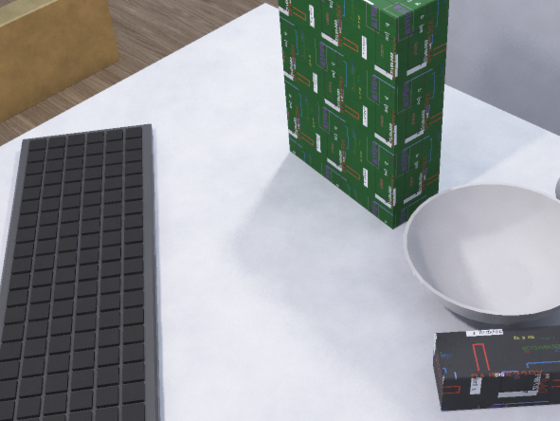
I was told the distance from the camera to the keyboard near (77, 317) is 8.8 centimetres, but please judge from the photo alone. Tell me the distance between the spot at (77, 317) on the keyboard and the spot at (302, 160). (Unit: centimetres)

The spot at (77, 317) on the keyboard and the spot at (302, 160) are 27.5 centimetres apart.

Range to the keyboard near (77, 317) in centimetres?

The camera depth at the keyboard near (77, 317) is 74.7 centimetres.

